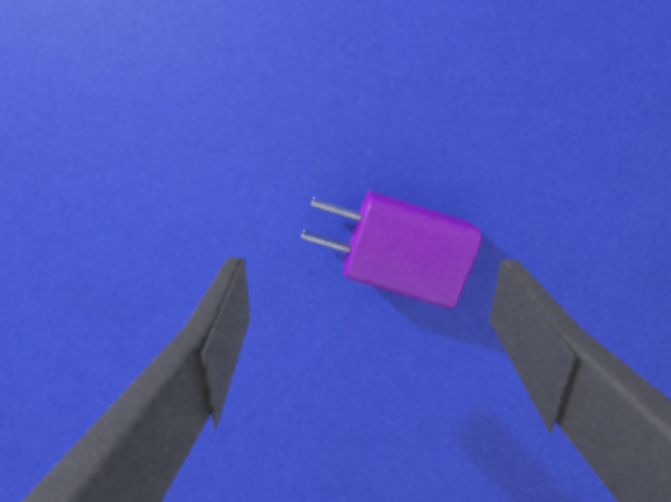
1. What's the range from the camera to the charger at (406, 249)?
roughly 0.137 meters
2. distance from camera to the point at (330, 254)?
roughly 0.16 meters
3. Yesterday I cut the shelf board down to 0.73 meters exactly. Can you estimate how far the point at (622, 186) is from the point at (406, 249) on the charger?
roughly 0.089 meters
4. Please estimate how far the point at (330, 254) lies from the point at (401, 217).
roughly 0.038 meters
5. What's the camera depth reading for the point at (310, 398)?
roughly 0.181 meters
